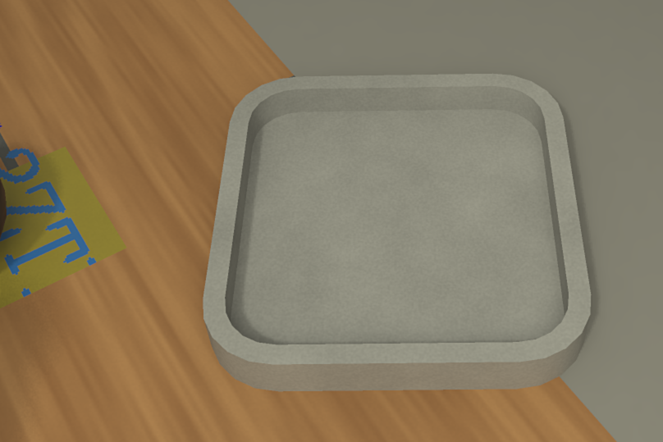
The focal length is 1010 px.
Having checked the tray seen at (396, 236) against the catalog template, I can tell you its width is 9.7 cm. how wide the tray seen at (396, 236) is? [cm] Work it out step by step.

True span: about 9.7 cm (your figure)
No estimate is needed, so the answer is 9.7 cm.
